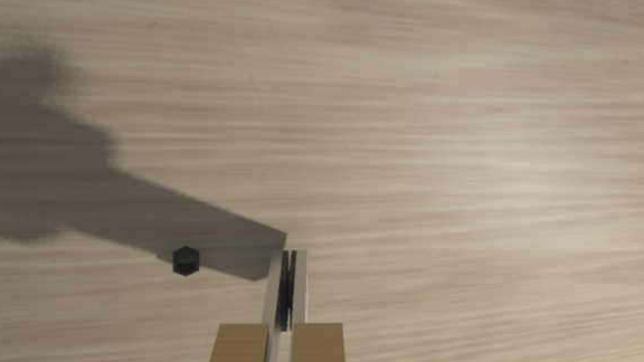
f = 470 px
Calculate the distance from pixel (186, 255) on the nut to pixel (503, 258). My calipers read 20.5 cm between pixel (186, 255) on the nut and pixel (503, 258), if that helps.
It comes to 20.5 cm.
